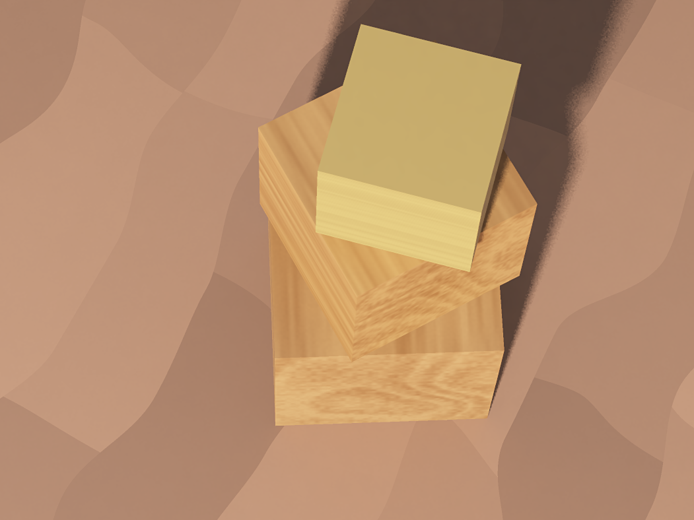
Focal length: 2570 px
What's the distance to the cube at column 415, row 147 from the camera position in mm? 440 mm
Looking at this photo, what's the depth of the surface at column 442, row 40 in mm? 570 mm
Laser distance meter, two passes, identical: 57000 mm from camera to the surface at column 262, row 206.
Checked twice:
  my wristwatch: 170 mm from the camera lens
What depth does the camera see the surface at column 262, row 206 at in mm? Roughly 506 mm. The 57000 mm figure must have the wrong number or unit.
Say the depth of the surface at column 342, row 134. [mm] 441 mm
